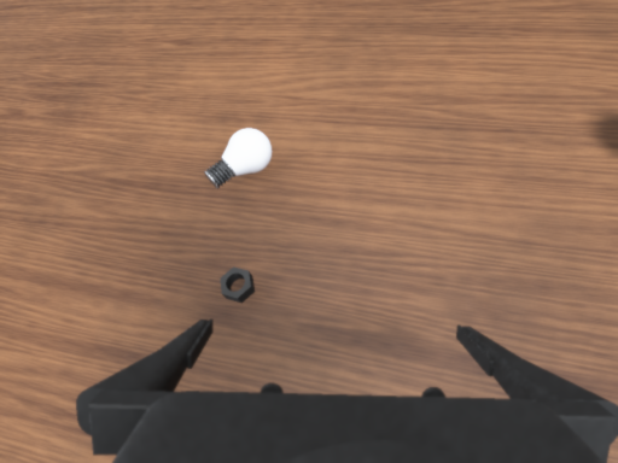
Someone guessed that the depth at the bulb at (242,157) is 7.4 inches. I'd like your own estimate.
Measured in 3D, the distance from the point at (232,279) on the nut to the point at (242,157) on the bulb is 2.9 inches.
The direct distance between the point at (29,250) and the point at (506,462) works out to 11 inches.
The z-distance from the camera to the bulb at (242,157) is 8.8 inches.
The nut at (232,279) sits 8.1 inches from the camera.
